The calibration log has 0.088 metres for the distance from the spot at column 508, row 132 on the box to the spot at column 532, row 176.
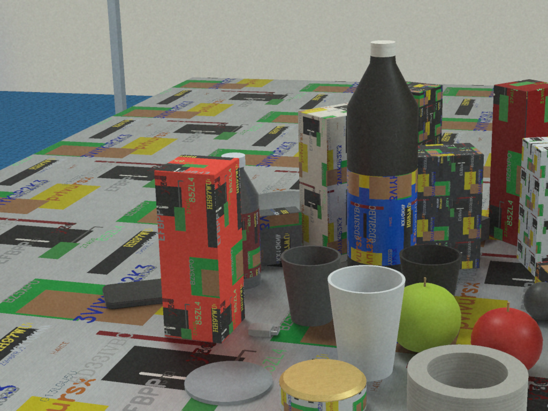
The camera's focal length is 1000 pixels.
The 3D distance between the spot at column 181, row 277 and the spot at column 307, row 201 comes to 0.222 metres.
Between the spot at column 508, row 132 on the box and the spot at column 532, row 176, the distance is 0.088 metres.
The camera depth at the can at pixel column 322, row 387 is 0.707 metres.
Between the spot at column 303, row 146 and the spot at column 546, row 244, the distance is 0.254 metres.
